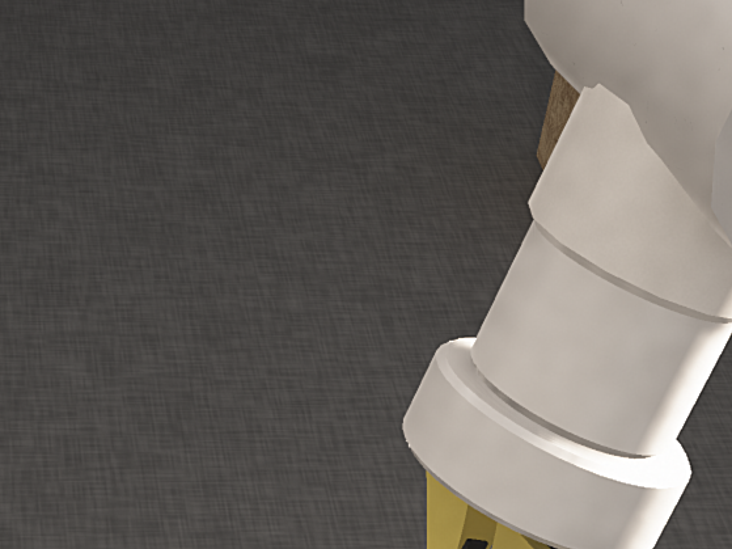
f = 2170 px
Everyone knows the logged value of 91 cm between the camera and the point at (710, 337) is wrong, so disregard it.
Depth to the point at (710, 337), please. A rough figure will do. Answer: 59 cm
